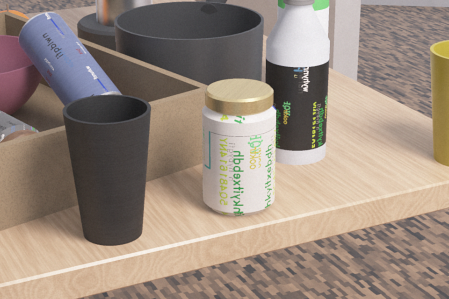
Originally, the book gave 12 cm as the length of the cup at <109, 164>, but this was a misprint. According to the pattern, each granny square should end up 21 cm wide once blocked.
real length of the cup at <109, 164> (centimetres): 13
